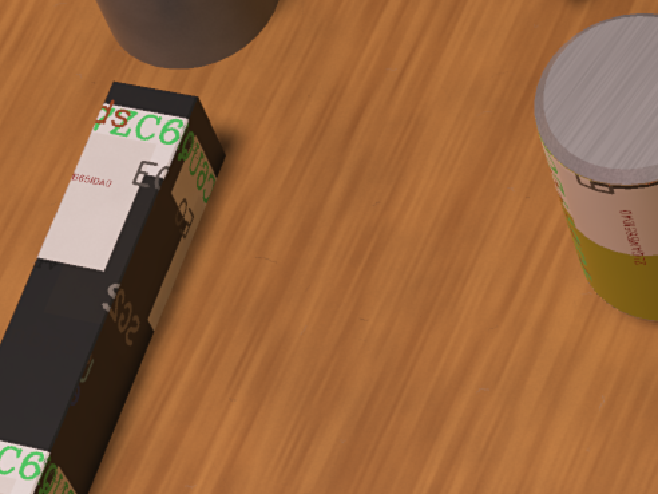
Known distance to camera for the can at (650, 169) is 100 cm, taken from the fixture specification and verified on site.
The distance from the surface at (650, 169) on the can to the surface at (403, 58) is 17.4 cm.
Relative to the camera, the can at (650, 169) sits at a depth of 100 cm.
